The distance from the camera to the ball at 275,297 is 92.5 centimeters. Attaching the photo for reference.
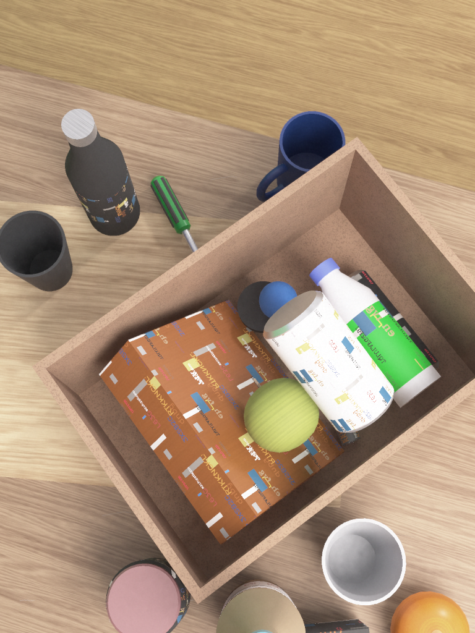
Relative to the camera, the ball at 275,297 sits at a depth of 92.5 centimeters.
